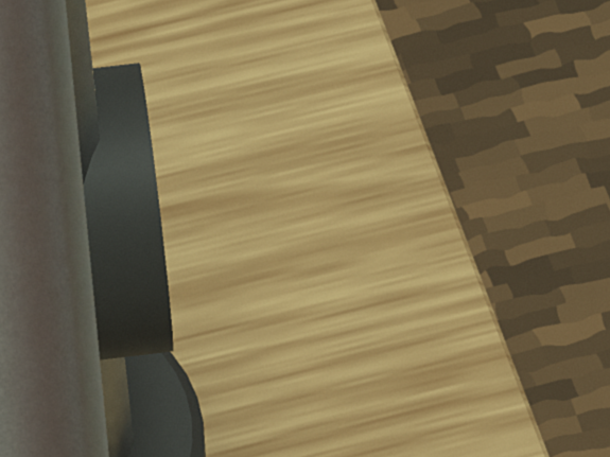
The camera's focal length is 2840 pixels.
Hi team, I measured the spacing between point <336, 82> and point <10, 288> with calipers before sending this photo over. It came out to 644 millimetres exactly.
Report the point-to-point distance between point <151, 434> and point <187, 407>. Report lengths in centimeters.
1.4
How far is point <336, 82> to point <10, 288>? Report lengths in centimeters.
64.4
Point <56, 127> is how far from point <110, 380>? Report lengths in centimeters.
45.8
